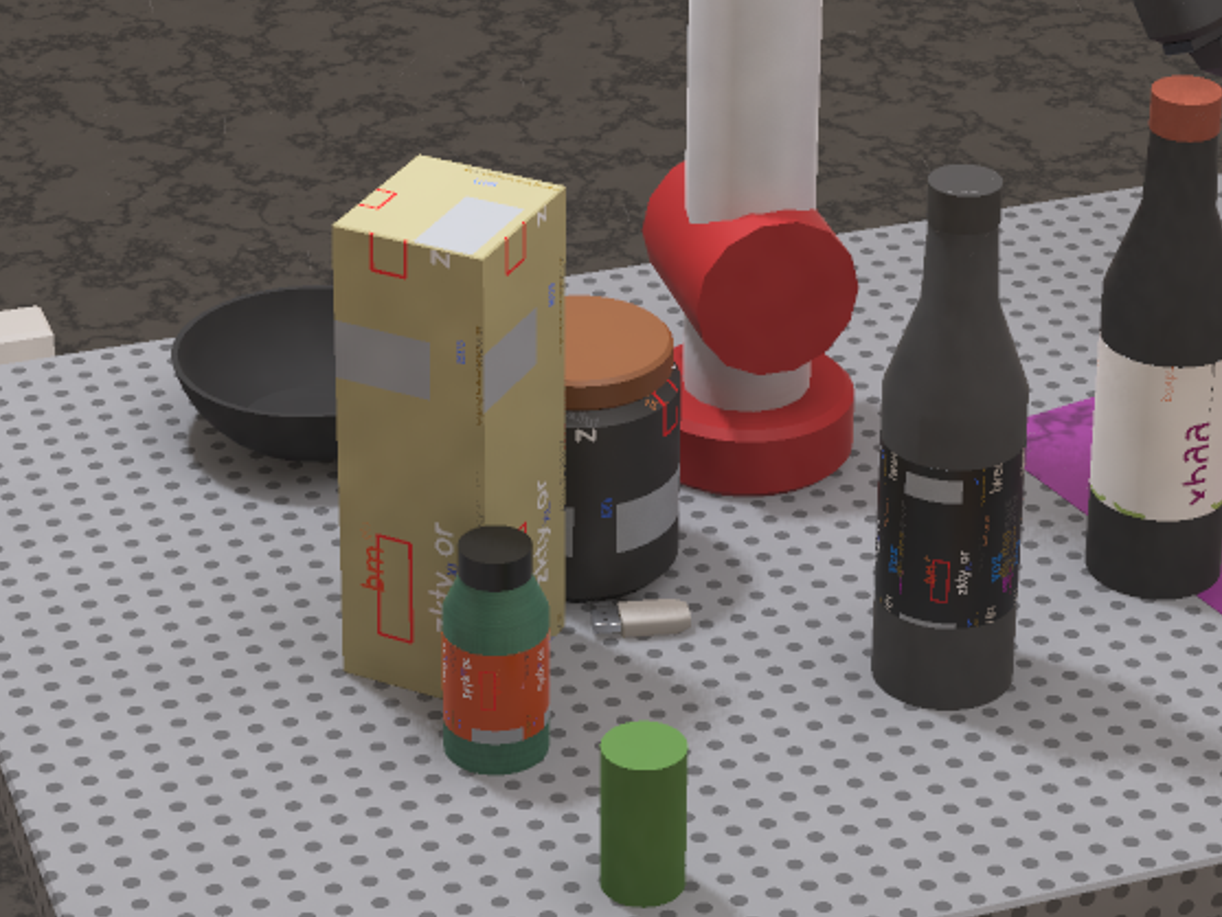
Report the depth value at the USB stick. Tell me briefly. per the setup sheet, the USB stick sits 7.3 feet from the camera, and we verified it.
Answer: The distance from the camera to the USB stick is 7.3 feet.
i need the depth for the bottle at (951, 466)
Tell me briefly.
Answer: Relative to the camera, the bottle at (951, 466) sits at a depth of 6.9 feet.
